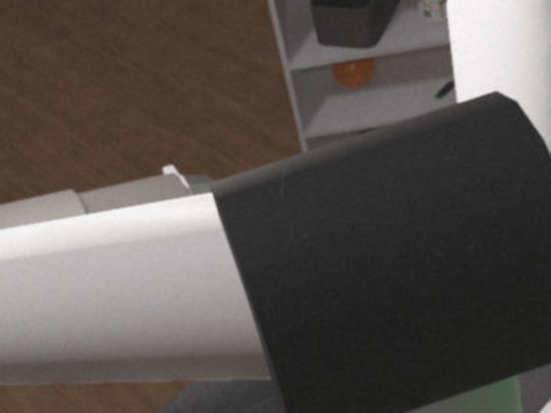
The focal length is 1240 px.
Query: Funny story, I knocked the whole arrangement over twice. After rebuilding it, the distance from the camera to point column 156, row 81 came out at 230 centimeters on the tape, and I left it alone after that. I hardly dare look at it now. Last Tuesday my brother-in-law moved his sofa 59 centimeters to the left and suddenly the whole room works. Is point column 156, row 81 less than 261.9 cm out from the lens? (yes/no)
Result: yes
